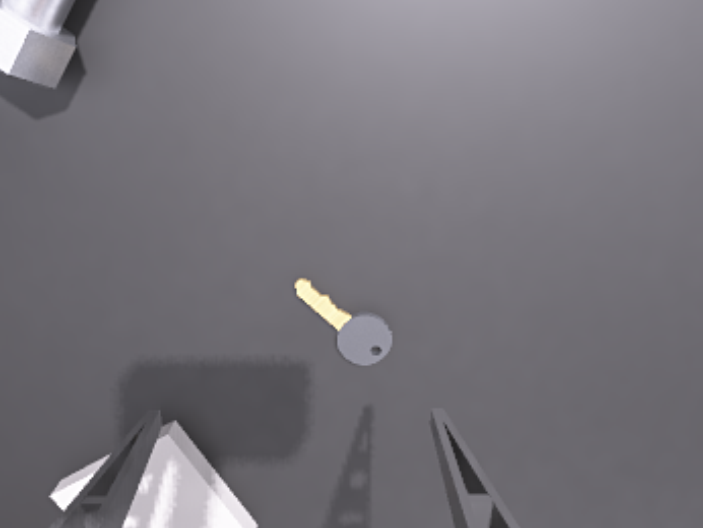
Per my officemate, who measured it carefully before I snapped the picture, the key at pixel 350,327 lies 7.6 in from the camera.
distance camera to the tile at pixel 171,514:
8.4 in
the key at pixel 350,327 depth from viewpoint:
7.6 in
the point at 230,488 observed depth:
8.7 in
